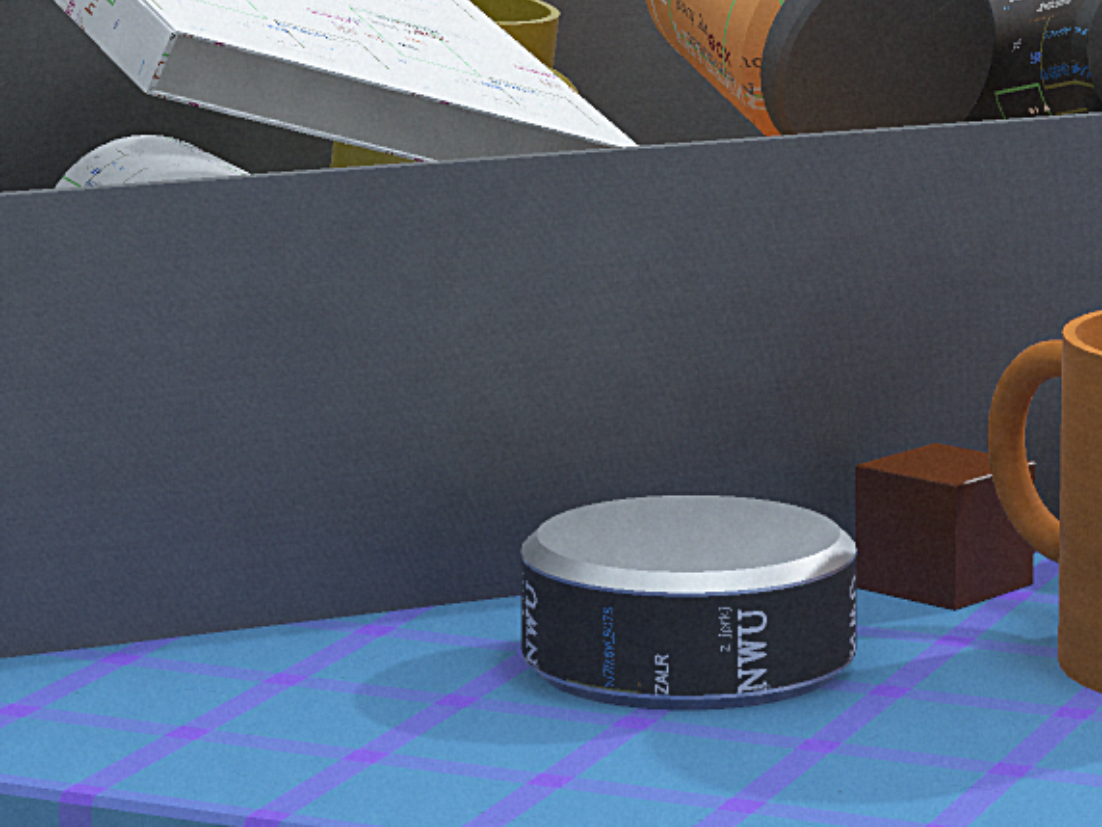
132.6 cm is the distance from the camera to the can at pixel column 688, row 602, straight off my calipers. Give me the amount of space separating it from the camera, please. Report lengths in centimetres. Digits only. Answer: 132.6
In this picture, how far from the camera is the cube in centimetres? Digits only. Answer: 145.6
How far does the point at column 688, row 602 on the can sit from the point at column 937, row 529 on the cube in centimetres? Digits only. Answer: 15.7
